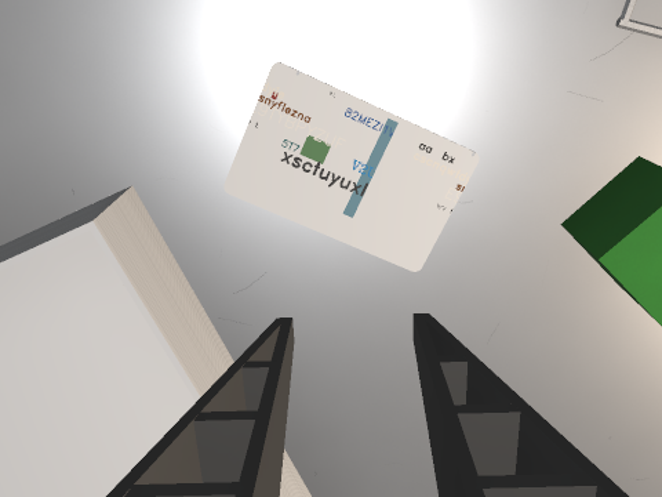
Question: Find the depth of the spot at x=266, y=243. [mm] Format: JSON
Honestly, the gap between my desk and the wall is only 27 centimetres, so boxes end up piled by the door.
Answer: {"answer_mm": 258}

